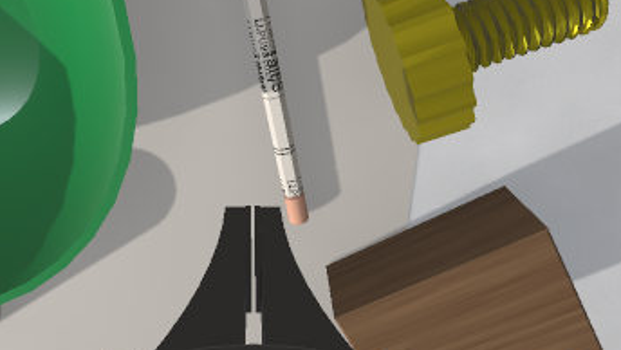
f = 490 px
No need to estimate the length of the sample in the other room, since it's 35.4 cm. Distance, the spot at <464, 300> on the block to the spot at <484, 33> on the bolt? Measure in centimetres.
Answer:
8.3 cm
